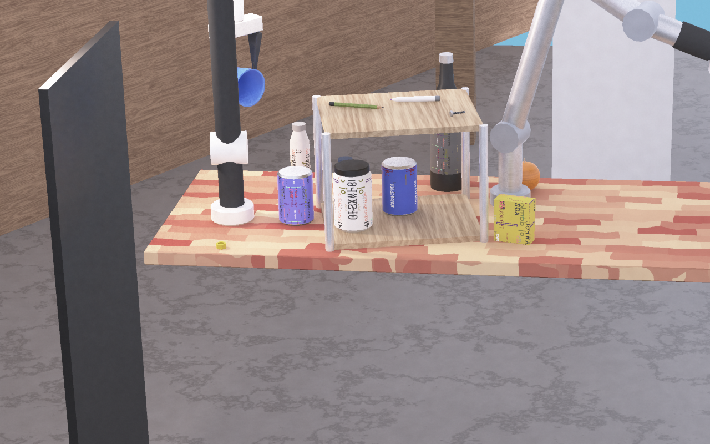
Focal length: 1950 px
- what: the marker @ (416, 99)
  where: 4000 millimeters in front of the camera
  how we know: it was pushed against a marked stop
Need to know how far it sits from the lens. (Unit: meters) 4
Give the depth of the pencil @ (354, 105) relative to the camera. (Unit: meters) 3.98
